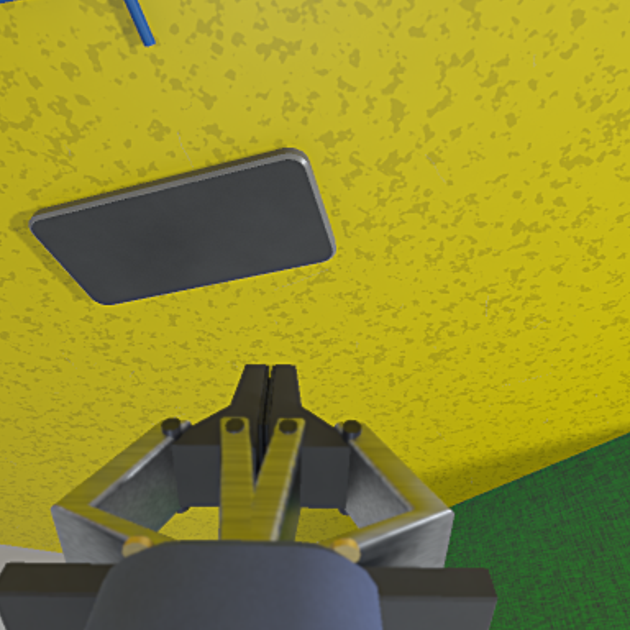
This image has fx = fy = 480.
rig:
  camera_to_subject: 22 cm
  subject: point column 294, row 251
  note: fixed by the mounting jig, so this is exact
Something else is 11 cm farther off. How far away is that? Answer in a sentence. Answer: That comes to 33 cm.
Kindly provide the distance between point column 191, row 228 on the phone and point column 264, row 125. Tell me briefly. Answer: 6 cm
